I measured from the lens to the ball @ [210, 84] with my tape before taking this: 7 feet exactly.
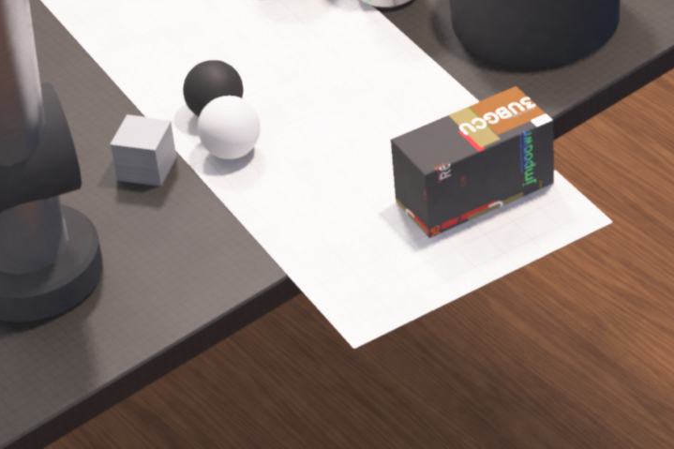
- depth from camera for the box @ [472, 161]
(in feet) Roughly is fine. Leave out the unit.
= 7
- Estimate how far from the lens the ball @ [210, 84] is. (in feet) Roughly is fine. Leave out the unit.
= 7
